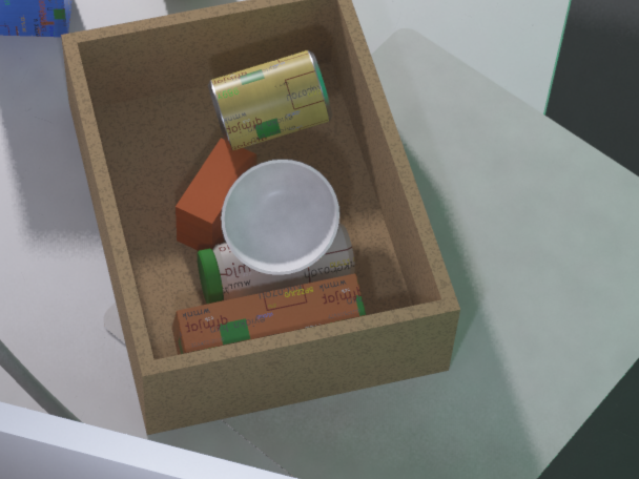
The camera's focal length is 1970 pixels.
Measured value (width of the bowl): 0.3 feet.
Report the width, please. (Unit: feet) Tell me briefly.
From what you told me, 0.3 feet.
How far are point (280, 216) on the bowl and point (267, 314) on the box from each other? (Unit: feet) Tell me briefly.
It comes to 0.3 feet.
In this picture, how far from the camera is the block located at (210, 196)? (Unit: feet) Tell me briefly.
5.1 feet.
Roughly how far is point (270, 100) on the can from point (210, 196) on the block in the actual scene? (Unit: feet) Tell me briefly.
Straight line: 0.3 feet.
